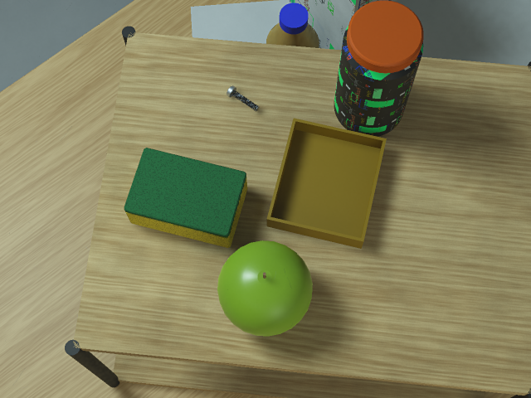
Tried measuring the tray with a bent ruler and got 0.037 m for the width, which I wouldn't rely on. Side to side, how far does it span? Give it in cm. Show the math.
Depth ≈ 79.6 cm
Endpoints: (278, 171), (373, 193)
Span in the image = √((373 - 278)² + (193 - 171)²) = 98 px
Focal length ≈ 870 px
Real span = depth × span in the image / focal length = 79.6 × 98 / 870 = 9.0 cm
